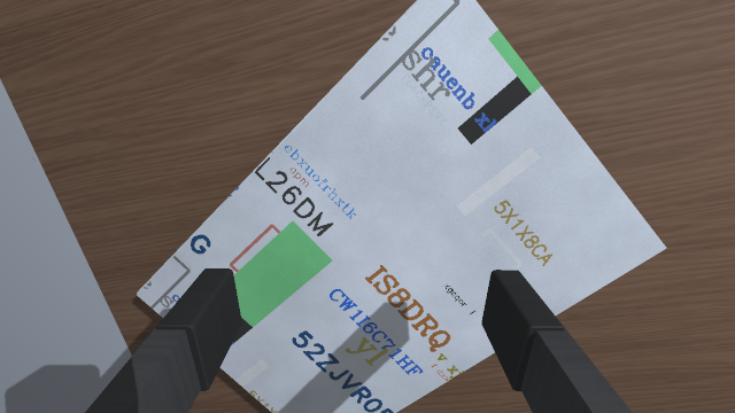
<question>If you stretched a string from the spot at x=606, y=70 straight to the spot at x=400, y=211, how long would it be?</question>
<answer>11.3 cm.</answer>
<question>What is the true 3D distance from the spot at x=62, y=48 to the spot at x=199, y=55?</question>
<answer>7.5 cm.</answer>
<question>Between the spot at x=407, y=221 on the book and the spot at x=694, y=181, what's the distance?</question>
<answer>14 cm.</answer>
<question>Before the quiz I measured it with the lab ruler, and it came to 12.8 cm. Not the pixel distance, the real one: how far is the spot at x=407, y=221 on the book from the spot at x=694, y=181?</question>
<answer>12.8 cm.</answer>
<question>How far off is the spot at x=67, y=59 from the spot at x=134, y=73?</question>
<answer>3.4 cm.</answer>
